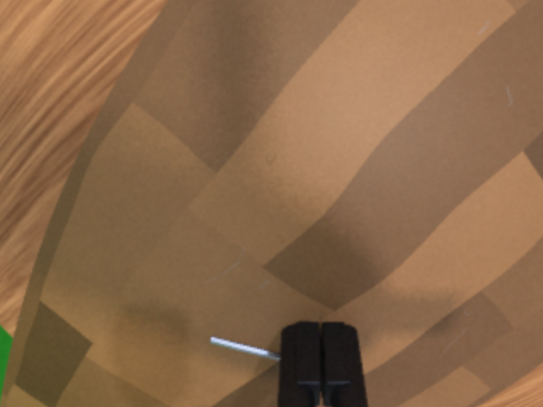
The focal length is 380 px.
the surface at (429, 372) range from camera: 6 in
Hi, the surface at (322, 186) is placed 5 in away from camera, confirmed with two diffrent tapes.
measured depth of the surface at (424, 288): 6 in
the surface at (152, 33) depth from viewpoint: 4 in
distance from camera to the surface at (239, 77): 4 in
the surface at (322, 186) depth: 5 in
